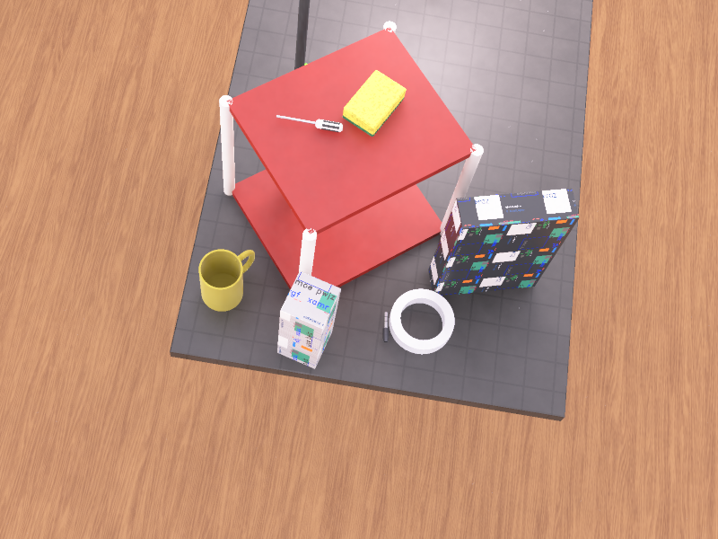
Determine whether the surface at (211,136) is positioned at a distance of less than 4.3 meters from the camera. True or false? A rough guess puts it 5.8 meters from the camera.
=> True
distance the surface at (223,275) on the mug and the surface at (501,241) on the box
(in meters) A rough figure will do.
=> Approximately 0.5 meters
